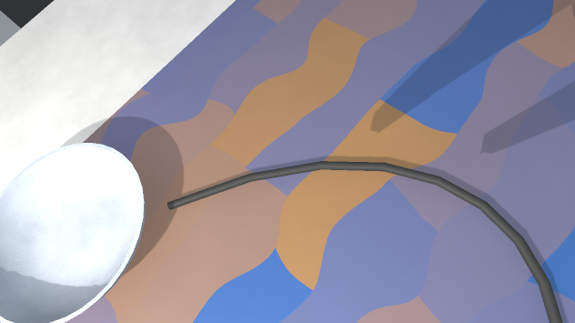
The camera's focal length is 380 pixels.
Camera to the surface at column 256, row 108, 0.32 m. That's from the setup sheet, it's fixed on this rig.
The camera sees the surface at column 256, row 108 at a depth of 0.32 m.
